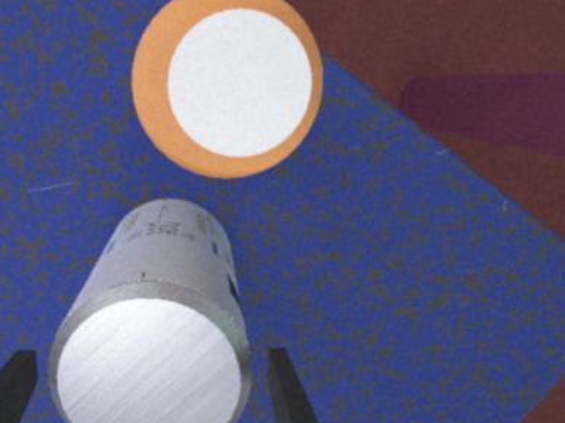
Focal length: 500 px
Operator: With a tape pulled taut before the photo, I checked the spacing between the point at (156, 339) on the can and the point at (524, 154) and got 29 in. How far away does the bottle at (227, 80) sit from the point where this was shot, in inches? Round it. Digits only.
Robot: 3
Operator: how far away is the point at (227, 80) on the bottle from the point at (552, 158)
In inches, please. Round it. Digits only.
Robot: 31
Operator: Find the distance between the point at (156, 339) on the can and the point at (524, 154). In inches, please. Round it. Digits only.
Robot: 29
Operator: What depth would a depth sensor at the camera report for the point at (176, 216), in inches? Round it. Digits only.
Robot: 7
